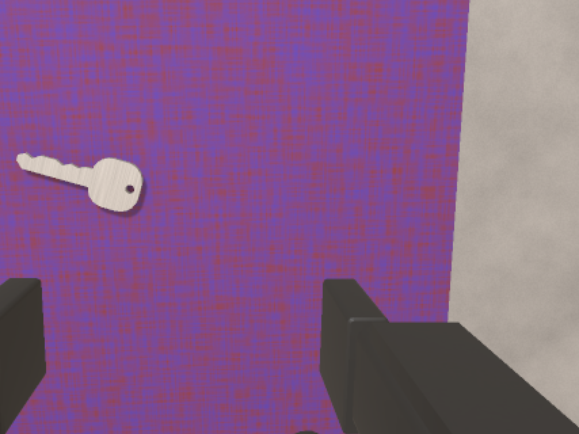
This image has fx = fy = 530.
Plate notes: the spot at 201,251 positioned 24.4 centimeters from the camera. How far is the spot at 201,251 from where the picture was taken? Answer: 24.4 centimeters.
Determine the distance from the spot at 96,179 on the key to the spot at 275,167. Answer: 8.1 centimeters.
